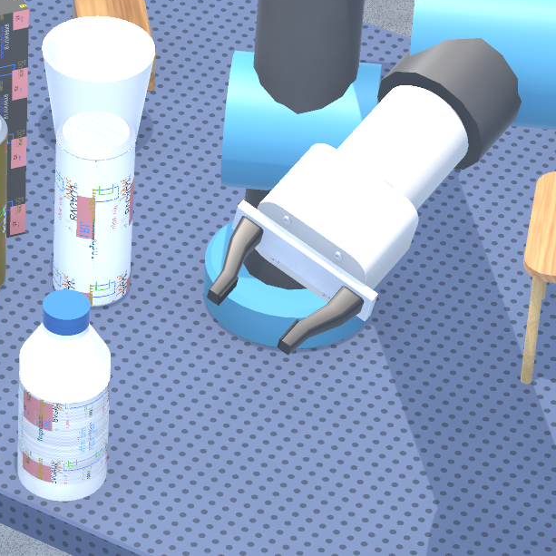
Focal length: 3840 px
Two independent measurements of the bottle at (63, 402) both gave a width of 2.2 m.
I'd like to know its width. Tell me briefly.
2.2 m can't be right. It looks like about 0.06 m.
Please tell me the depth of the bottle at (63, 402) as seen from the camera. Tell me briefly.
The camera is 2.42 m from the bottle at (63, 402).
